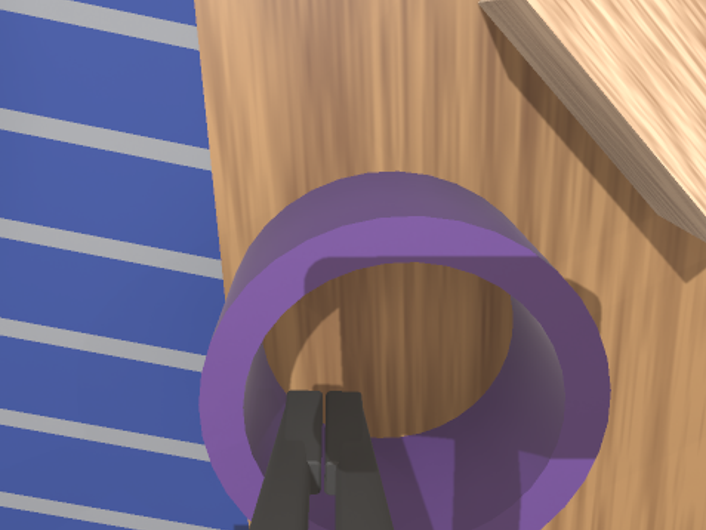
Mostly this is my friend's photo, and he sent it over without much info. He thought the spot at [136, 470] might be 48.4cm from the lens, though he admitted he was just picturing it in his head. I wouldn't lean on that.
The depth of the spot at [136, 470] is 22.5cm.
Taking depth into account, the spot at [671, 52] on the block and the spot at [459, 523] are 12.2cm apart.
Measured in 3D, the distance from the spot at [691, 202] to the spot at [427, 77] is 7.2cm.
